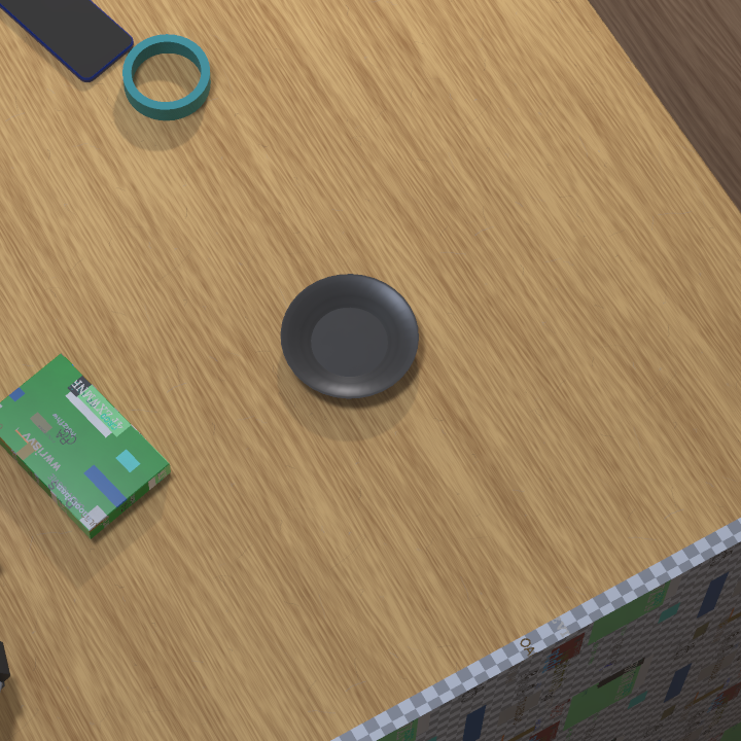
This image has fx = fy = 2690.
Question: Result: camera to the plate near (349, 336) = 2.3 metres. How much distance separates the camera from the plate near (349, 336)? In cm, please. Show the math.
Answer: Distance = 230.0 cm, as given
So the depth is 230.0 cm.
